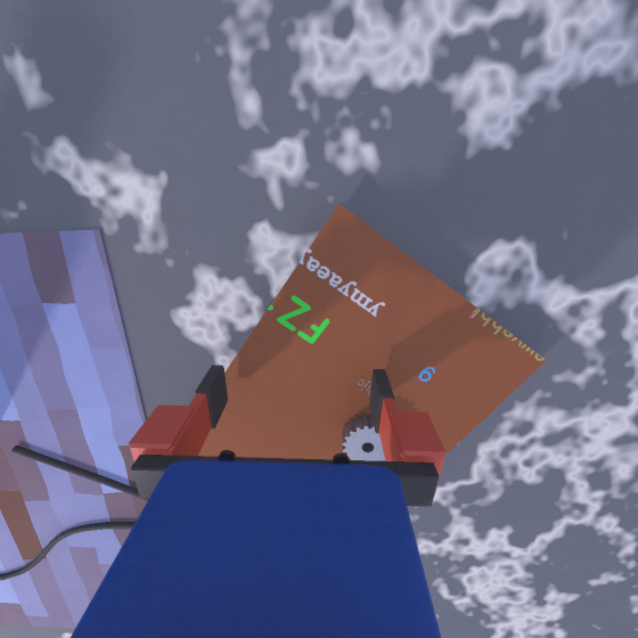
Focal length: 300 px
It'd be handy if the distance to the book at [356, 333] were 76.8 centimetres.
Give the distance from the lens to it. 14.1 centimetres
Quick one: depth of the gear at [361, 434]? 14.5 centimetres
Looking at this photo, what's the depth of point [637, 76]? 11.5 centimetres
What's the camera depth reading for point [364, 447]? 15.1 centimetres
